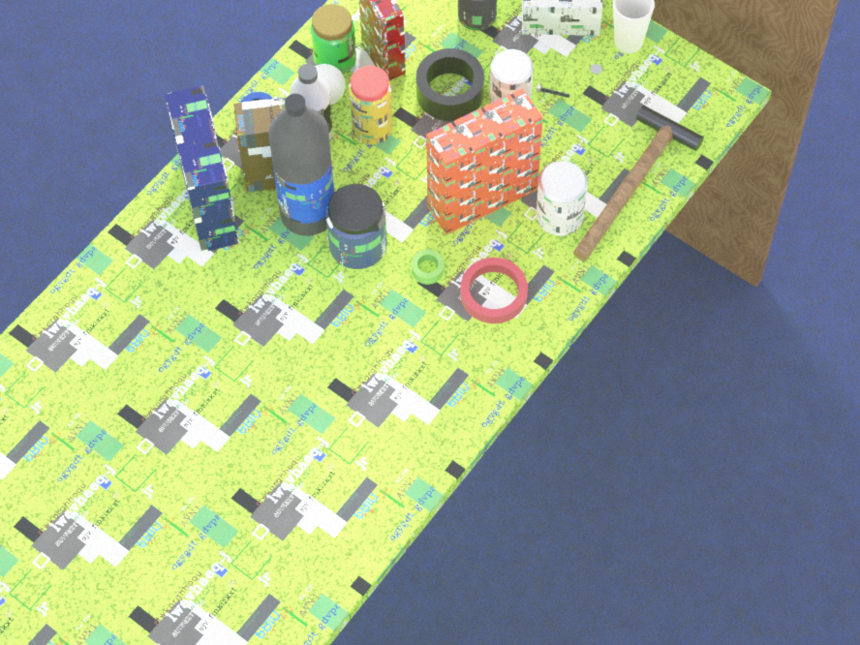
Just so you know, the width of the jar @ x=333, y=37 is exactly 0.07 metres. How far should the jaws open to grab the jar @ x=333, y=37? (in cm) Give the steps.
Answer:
Real size ≈ 7.0 cm, as given
There's nothing to calculate: the width is 7.0 cm.
